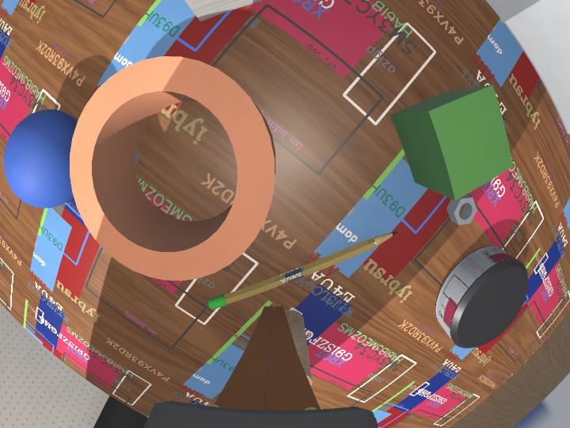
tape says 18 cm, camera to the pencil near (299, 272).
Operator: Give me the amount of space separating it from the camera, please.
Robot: 18 cm
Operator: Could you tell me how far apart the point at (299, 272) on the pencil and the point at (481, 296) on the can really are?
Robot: 13.8 cm
